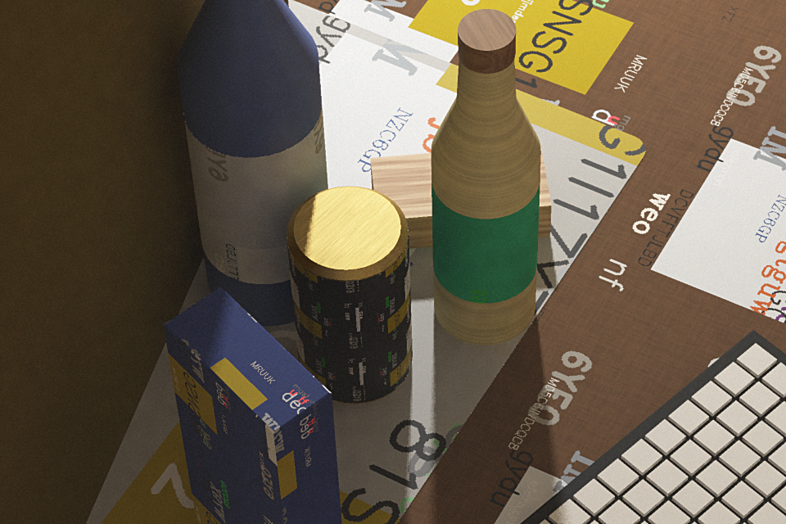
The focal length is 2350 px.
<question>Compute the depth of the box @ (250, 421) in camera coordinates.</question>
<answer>About 1133 mm.</answer>
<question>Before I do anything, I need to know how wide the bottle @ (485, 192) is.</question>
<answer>59 mm, roughly.</answer>
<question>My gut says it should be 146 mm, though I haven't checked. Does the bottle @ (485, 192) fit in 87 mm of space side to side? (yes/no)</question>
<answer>yes</answer>
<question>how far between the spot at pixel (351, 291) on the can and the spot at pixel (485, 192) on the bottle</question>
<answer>Somewhere around 90 mm.</answer>
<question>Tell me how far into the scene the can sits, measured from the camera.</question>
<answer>Somewhere near 1258 mm.</answer>
